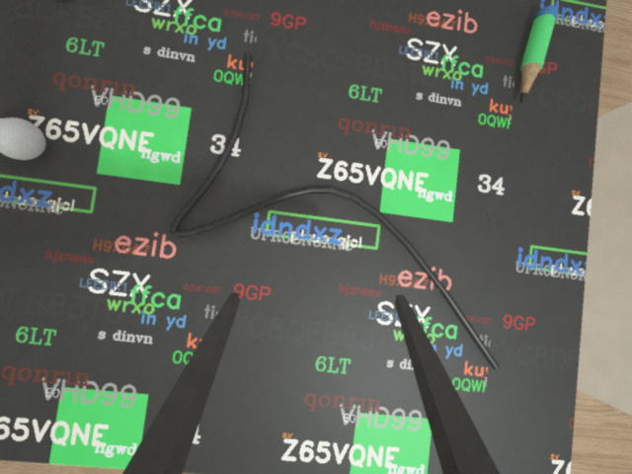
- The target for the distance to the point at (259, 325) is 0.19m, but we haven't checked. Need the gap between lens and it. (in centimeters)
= 24.6
